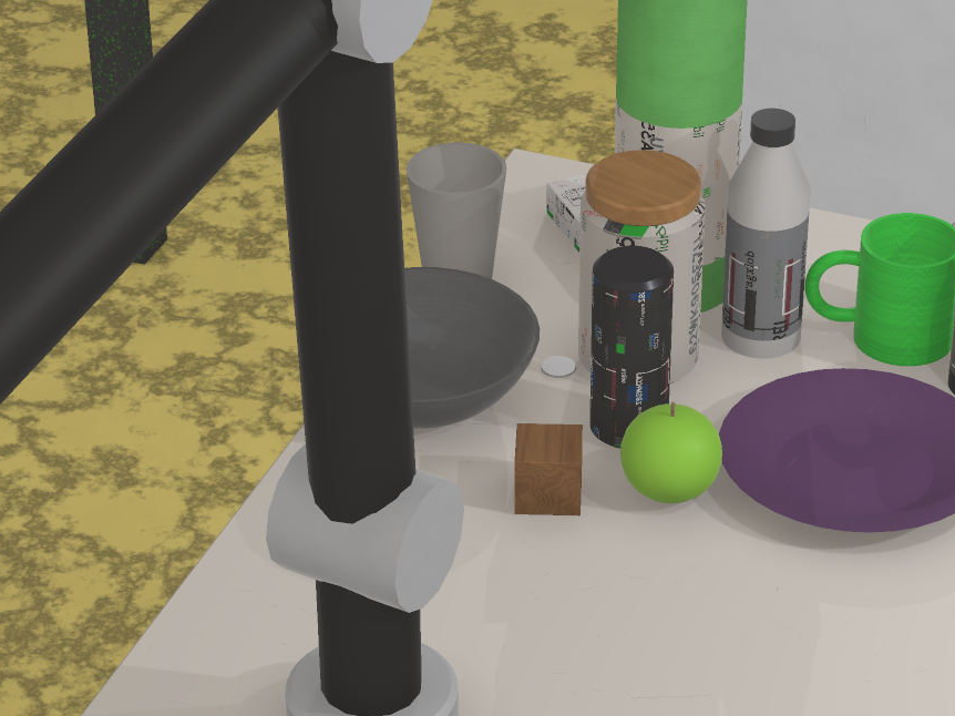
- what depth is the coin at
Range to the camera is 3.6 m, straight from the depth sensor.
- No need to estimate: it's 3.6 m.
